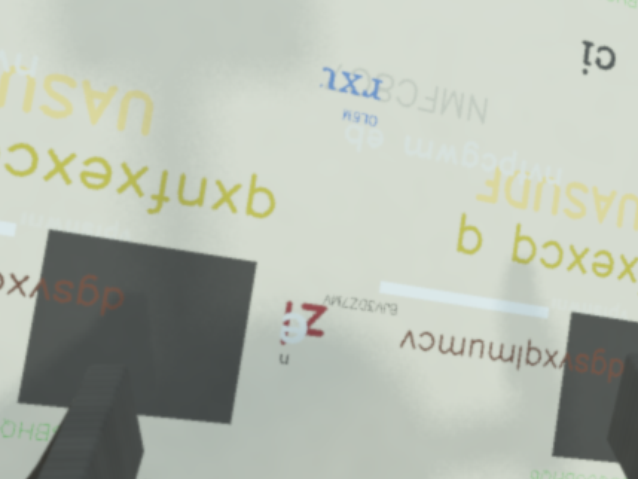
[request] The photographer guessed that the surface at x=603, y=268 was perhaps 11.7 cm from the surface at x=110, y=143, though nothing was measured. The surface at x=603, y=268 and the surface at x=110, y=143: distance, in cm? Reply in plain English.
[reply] Around 14.9 cm.
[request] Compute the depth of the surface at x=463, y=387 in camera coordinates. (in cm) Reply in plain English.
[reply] About 20.2 cm.
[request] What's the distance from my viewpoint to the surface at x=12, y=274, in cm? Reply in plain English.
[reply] Around 17.7 cm.
